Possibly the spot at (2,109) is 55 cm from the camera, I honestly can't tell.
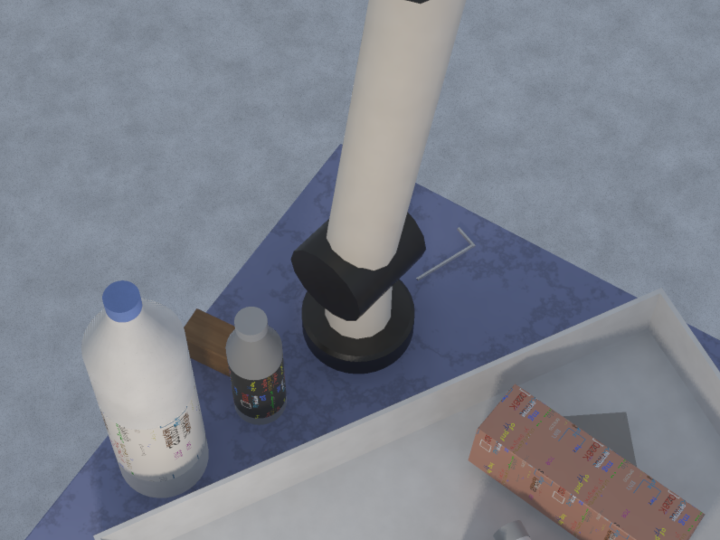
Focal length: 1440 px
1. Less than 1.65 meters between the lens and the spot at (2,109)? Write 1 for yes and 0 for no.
0
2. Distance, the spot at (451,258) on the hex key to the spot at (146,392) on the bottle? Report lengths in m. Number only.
0.45
